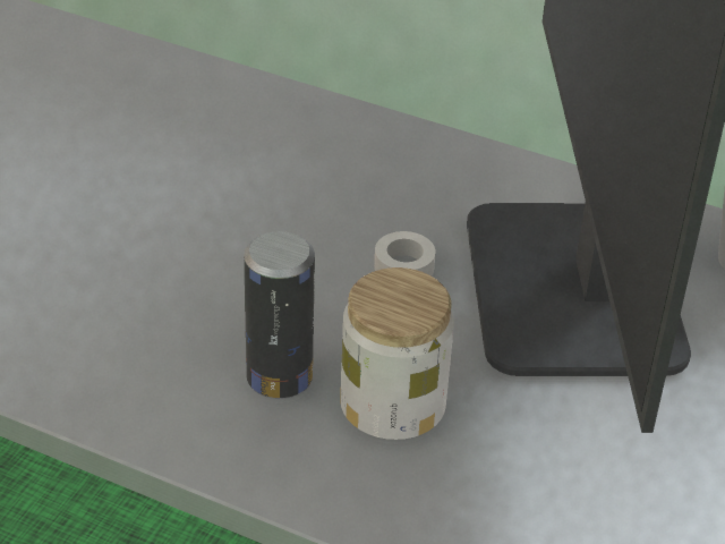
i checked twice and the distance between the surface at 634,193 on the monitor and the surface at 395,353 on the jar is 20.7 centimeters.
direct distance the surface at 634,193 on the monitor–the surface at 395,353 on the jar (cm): 20.7
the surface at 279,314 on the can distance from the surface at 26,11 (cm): 65.7
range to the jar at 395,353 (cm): 110.2
